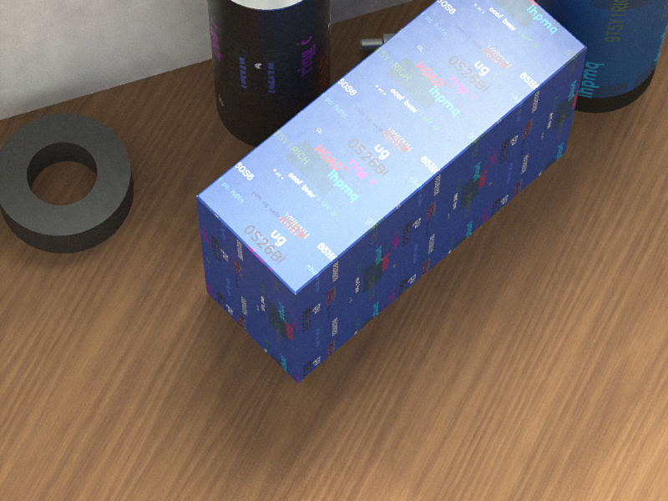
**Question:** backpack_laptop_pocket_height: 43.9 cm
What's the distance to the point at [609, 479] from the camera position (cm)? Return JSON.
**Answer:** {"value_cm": 101.1}

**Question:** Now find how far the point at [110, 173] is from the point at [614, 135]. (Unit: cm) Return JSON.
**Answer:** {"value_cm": 23.4}

